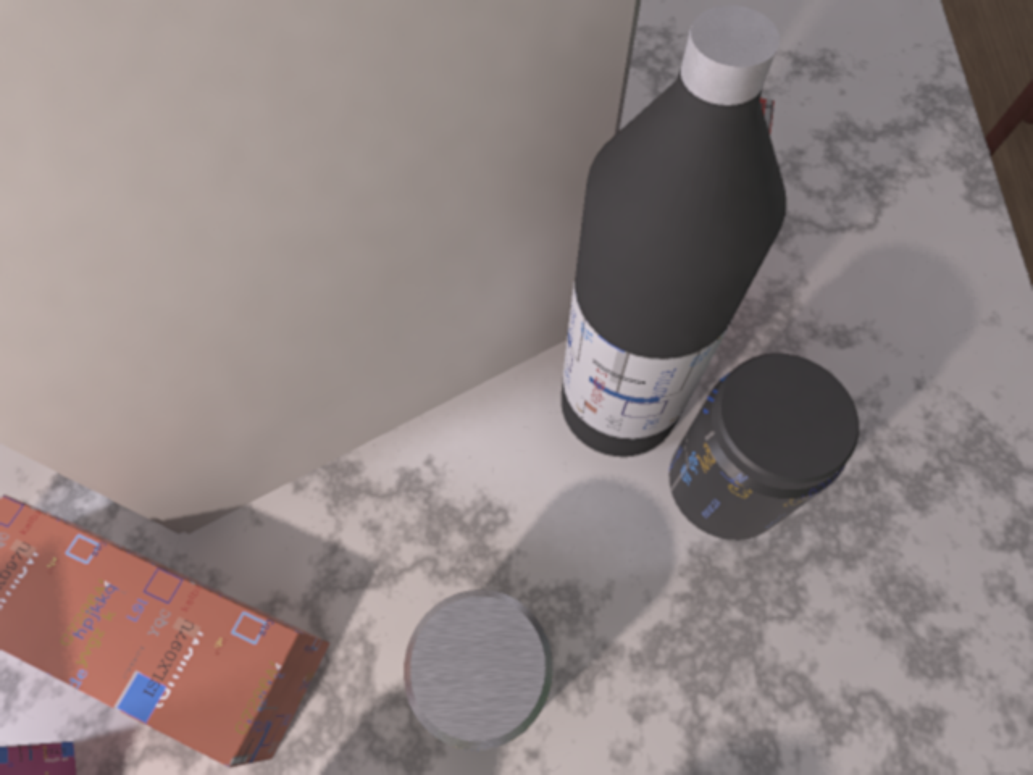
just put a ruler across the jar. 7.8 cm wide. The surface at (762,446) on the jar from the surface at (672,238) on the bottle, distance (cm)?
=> 14.2 cm
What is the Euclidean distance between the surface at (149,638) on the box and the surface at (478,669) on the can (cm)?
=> 19 cm
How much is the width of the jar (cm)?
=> 7.8 cm
